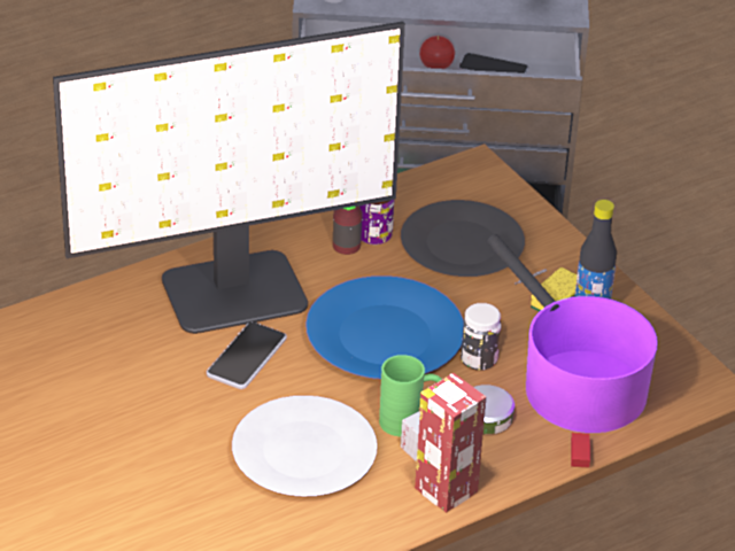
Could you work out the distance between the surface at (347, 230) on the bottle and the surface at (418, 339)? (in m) around 0.26 m
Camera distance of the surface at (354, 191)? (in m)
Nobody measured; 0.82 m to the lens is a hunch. around 3.61 m
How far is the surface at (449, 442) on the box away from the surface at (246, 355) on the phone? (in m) around 0.48 m
